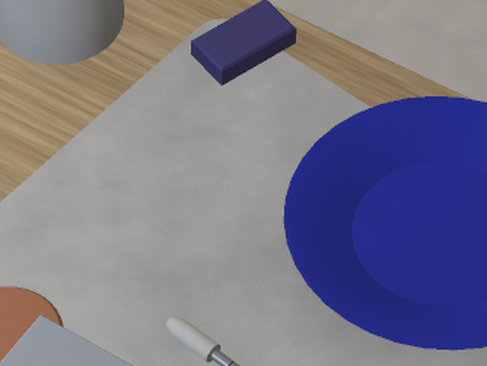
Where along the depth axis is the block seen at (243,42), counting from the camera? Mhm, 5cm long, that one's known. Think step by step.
True size = 5.0 cm, as given
Opposite edges: (203, 65), (285, 17)
Size in pixels = sqrt((285 - 203)**2 + (65 - 17)**2) = 95 px
Focal length ~ 2860 px
Distance from the camera = focal length * true size / size in pixels = 2860 * 5.0 / 95 = 150.5 cm
